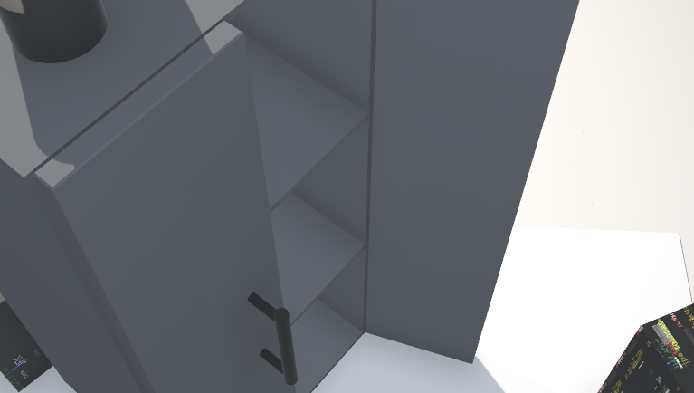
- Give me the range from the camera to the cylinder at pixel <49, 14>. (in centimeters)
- ~39.9 centimetres
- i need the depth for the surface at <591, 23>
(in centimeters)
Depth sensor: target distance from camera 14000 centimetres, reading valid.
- I think there's been a mix-up: it looks like 213.1 centimetres, not 14000 centimetres.
